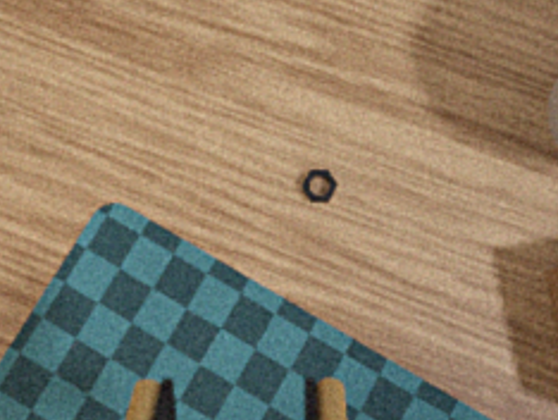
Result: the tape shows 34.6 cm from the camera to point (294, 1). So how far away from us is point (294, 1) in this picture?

34.6 cm

